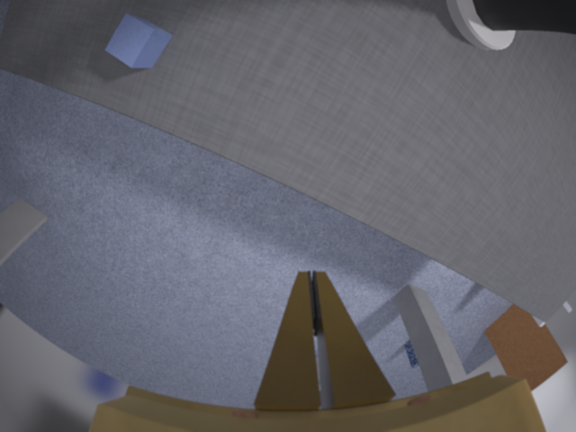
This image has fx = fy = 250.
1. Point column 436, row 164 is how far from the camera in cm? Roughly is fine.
23 centimetres
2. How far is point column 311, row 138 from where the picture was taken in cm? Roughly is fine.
22 centimetres
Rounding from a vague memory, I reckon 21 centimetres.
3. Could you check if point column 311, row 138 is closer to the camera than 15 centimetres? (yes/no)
no
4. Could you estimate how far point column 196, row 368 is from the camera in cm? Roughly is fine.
194 centimetres
